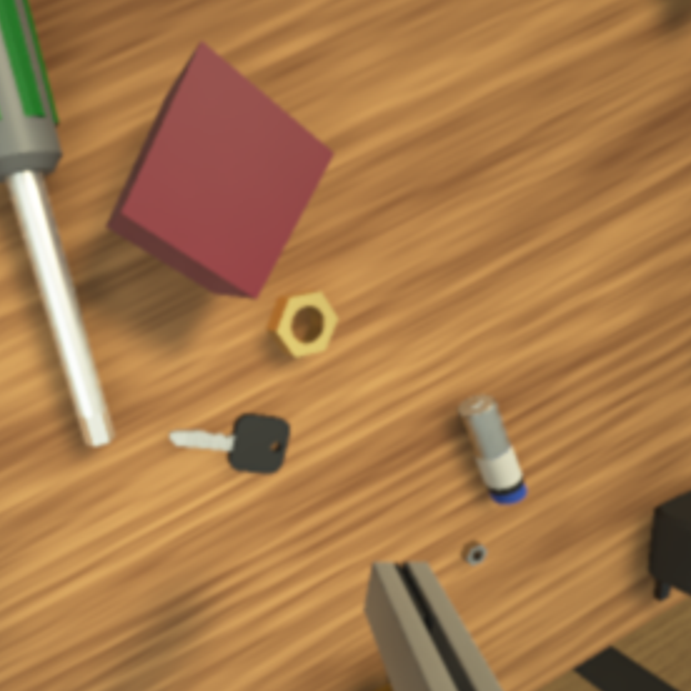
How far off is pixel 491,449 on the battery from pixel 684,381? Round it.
12cm
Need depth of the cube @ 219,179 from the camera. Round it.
13cm
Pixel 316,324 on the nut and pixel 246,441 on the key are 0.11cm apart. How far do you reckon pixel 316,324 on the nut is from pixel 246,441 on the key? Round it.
I think there's been a mix-up: it looks like 5cm, not 0.11cm.
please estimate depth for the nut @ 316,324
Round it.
19cm
